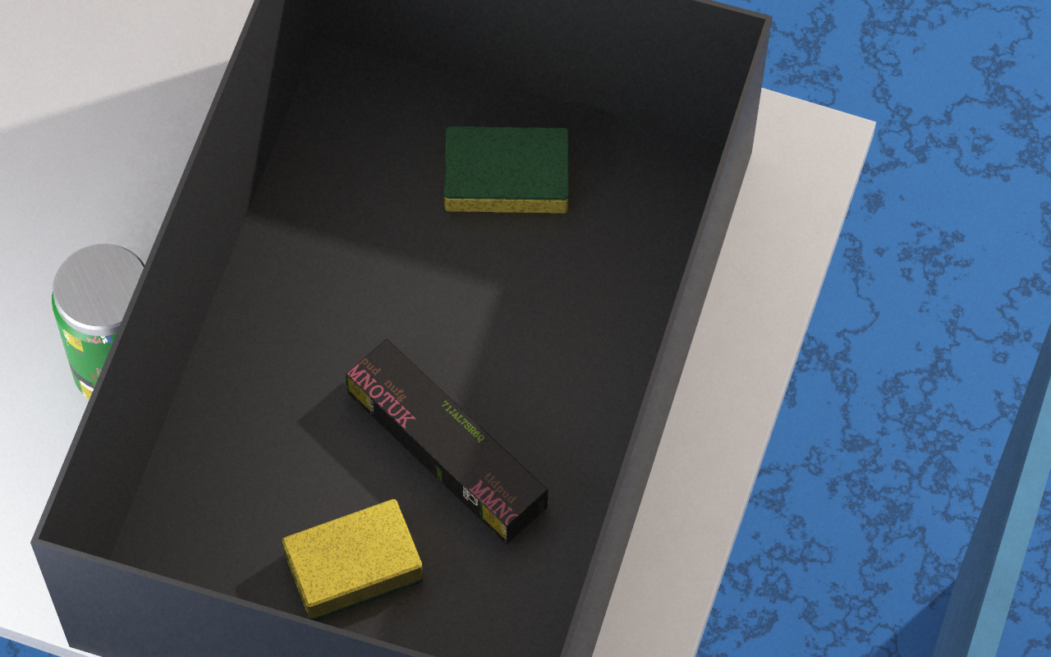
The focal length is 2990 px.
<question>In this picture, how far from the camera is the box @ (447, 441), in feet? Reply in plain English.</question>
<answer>The box @ (447, 441) has a depth from the camera of 7.9 ft.</answer>
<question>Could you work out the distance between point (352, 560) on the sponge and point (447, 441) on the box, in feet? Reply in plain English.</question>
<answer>In the real scene, point (352, 560) on the sponge and point (447, 441) on the box are separated by 0.4 ft, point to point.</answer>
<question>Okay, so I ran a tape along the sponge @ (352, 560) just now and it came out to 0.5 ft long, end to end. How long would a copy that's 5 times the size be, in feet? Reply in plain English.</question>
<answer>It works out to 2.5 ft.</answer>
